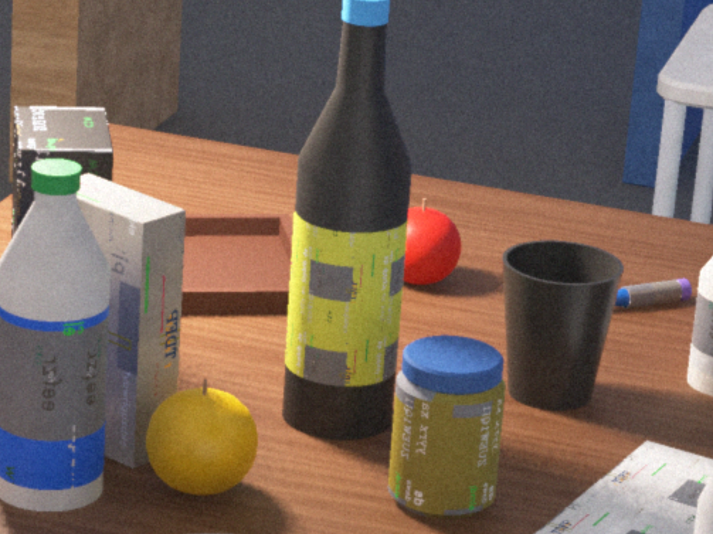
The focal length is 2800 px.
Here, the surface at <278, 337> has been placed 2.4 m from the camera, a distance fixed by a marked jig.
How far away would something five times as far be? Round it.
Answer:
That comes to 12 m.
